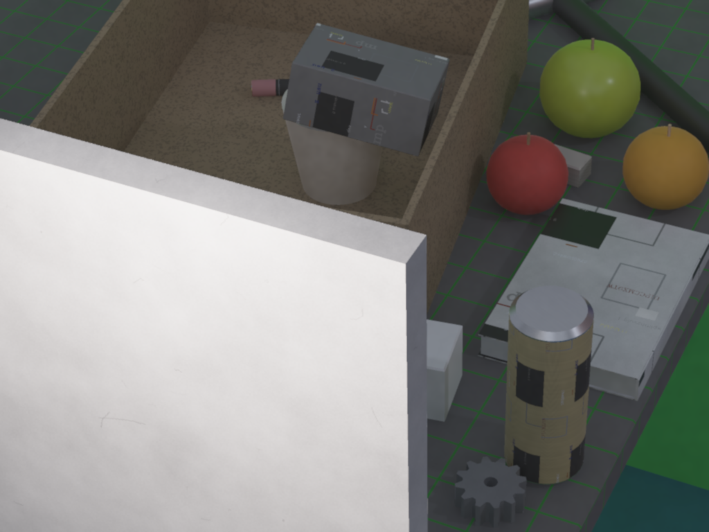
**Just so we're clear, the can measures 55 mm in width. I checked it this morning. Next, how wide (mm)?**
55 mm.

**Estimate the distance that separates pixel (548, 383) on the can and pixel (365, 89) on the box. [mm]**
321 mm.

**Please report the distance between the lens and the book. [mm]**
1420 mm.

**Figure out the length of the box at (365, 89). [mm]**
122 mm.

